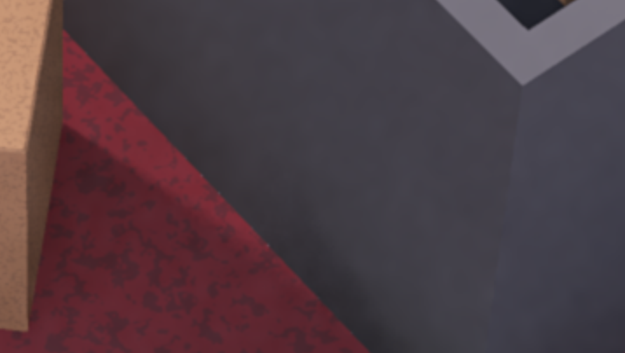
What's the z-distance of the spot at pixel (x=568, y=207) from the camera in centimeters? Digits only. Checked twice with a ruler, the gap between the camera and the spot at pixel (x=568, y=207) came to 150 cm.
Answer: 150
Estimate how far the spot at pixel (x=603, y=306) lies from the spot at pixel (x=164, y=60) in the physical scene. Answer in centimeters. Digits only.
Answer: 17.6
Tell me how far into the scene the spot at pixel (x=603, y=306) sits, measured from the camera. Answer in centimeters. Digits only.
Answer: 157.6
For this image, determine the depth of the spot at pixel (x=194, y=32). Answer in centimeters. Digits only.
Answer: 159.2
